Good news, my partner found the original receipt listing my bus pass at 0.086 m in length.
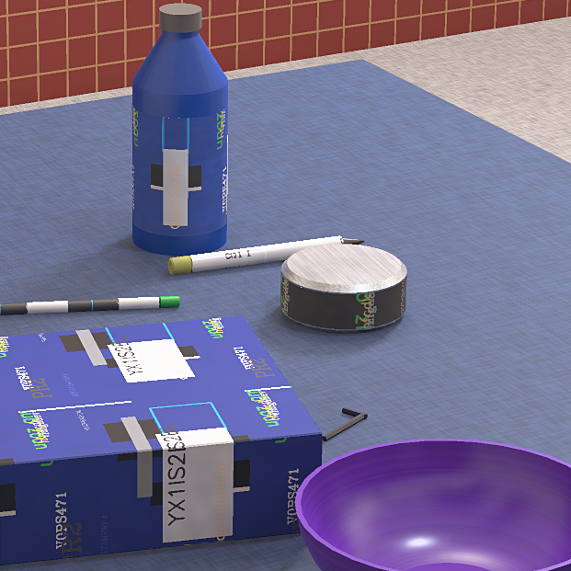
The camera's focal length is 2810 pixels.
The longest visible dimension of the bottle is 0.18 m.
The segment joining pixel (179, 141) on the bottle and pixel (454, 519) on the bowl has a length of 0.49 m.
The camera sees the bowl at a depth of 1.57 m.
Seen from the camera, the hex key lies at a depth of 1.73 m.
